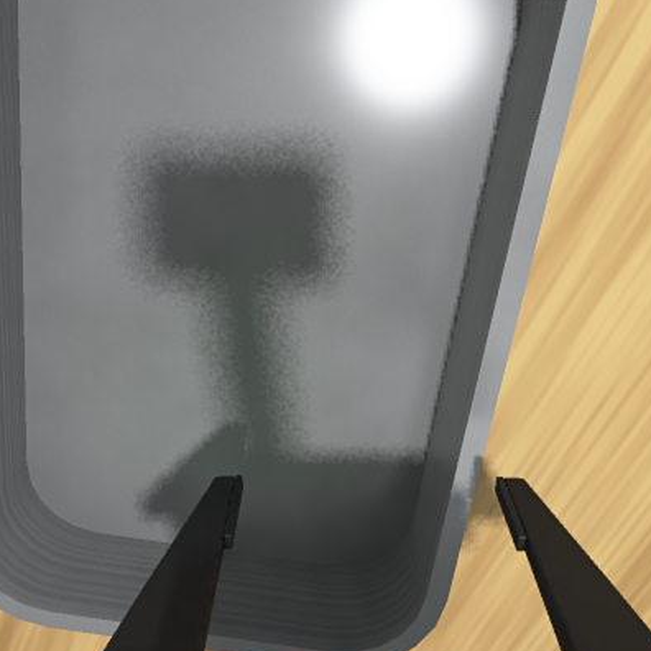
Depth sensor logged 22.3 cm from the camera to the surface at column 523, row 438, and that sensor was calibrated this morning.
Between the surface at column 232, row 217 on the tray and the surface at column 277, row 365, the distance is 5.2 cm.
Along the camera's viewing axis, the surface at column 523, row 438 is 22.3 cm out.
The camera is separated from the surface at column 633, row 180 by 19.3 cm.
